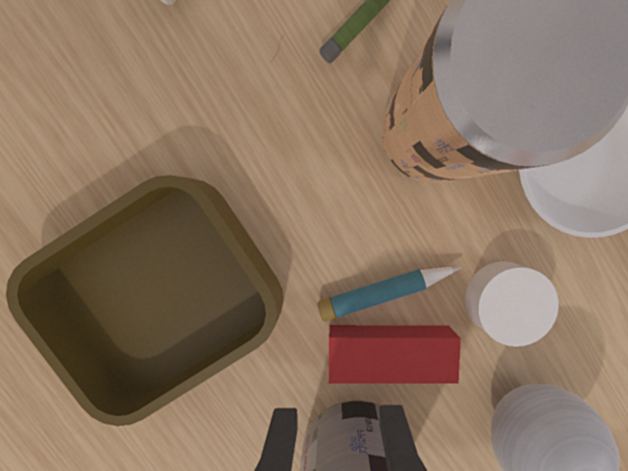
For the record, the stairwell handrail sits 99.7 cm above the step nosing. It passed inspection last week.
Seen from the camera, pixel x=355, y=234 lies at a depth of 23.3 cm.
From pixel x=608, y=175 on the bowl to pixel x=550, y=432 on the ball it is 16.2 cm.
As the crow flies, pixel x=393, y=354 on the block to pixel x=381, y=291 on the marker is 3.9 cm.
